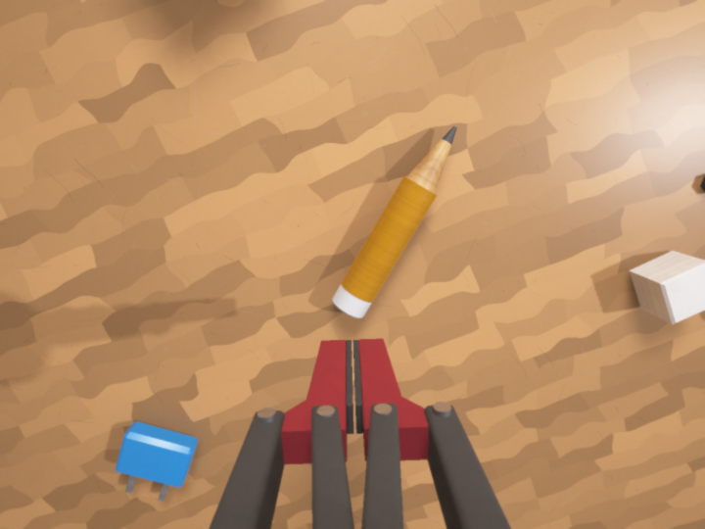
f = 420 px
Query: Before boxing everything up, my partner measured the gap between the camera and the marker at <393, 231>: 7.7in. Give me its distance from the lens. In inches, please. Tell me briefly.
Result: Depth: 7.7in.
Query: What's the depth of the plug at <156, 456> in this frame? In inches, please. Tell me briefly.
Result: That's 9in.
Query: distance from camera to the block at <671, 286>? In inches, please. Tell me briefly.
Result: Depth: 8in.
